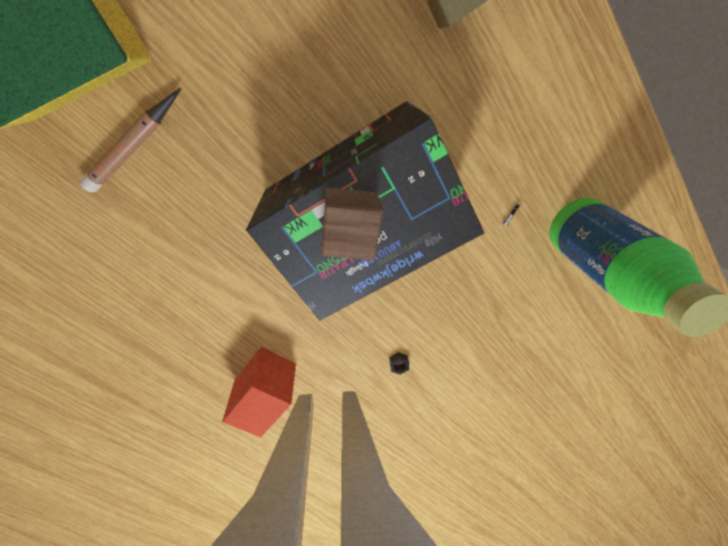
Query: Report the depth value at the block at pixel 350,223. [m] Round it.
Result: 0.21 metres
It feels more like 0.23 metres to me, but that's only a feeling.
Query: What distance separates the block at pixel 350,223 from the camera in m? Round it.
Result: 0.21 metres
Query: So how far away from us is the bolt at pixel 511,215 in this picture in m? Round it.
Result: 0.33 metres
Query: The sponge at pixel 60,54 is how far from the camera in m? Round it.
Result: 0.22 metres
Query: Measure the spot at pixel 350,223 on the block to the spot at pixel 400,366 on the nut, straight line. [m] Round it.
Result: 0.24 metres
